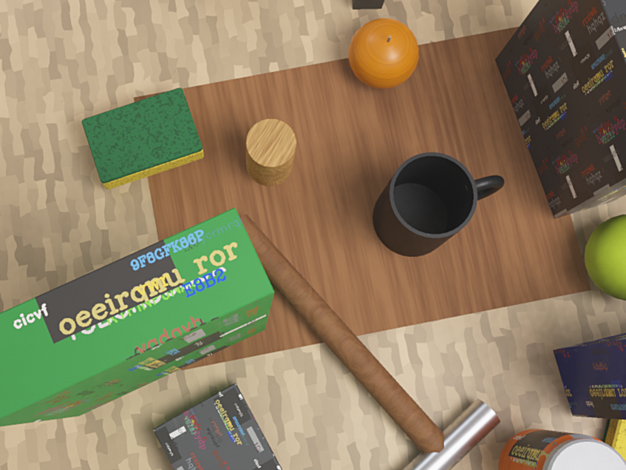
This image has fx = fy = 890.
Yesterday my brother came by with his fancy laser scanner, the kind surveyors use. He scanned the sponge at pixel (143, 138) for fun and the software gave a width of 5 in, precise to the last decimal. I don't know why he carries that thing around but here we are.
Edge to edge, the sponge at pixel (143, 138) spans 5 in.
